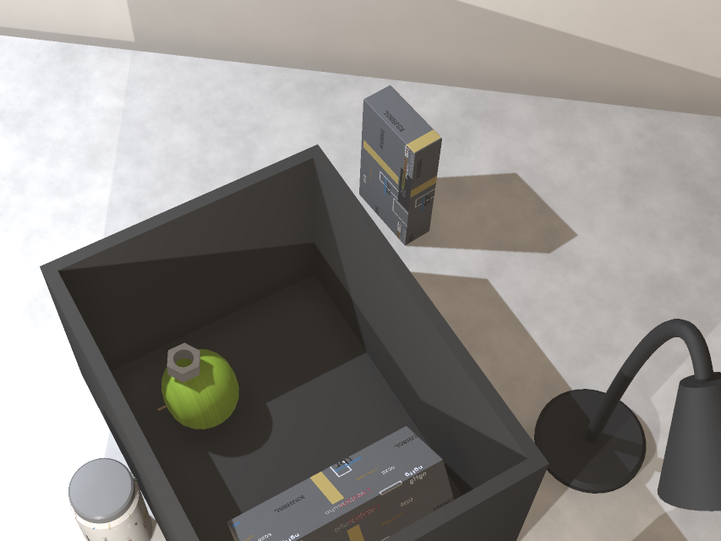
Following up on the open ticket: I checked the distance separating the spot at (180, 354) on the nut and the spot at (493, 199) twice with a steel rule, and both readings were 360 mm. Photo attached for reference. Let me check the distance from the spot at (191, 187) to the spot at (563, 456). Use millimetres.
437
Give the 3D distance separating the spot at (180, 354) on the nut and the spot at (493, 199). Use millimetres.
360
